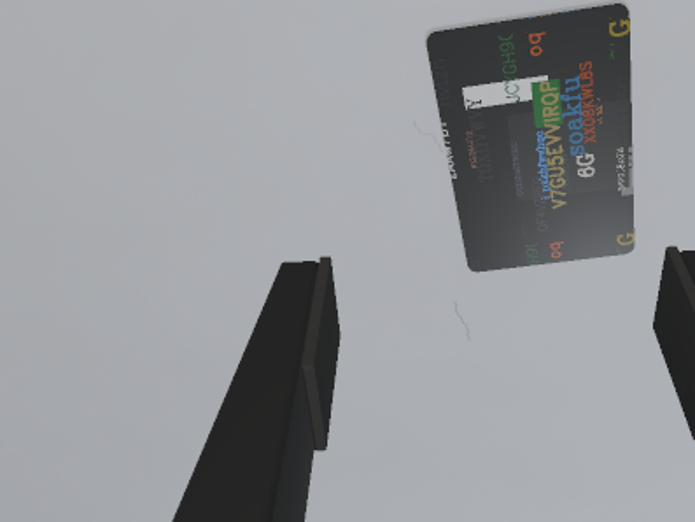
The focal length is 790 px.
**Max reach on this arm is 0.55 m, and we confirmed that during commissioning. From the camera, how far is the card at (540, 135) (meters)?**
Around 0.22 m.

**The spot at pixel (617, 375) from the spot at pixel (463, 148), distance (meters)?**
Close to 0.12 m.

